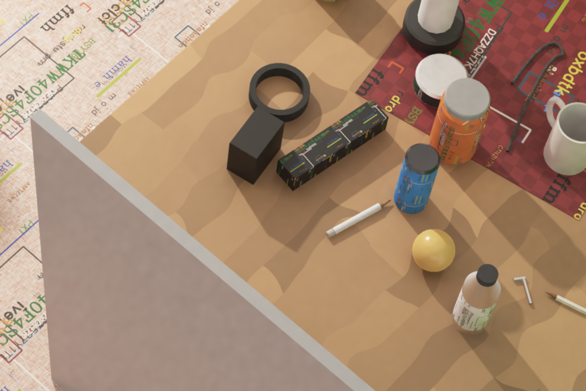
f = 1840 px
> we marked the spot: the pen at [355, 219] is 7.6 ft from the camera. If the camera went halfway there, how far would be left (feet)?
3.8 ft
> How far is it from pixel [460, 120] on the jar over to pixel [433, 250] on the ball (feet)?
0.5 ft
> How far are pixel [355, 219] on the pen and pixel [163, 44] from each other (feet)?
3.3 ft
